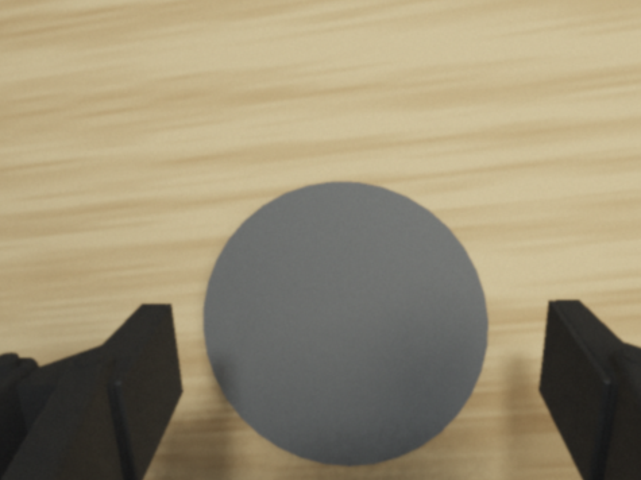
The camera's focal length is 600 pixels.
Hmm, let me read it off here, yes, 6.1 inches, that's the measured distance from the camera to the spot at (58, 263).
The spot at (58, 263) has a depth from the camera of 6.1 inches.
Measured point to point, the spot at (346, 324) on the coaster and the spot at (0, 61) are 4.3 inches apart.
